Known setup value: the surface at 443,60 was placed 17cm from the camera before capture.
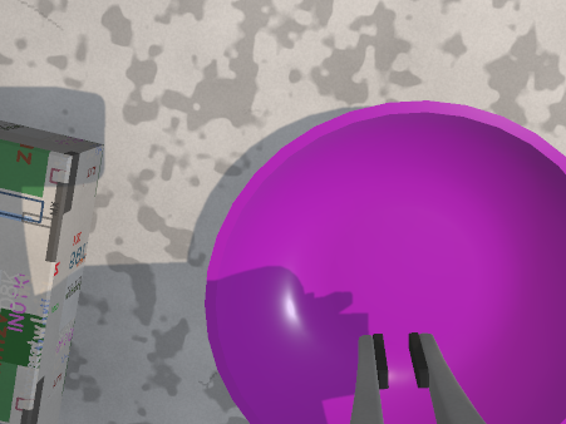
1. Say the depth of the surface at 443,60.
17cm
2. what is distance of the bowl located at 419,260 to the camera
18.2cm
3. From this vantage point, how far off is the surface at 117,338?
20.2cm
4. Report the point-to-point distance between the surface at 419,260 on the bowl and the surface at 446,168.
3.1cm
